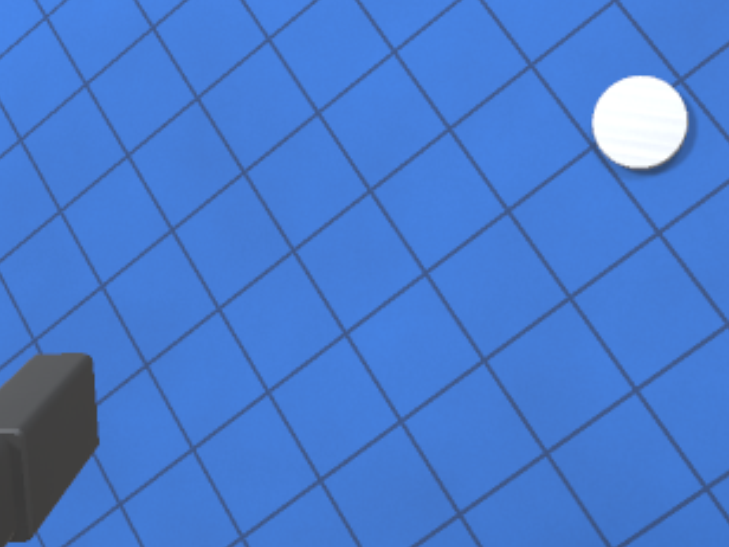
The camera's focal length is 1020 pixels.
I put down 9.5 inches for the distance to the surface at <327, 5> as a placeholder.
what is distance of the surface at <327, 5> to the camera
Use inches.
Roughly 8.7 inches.

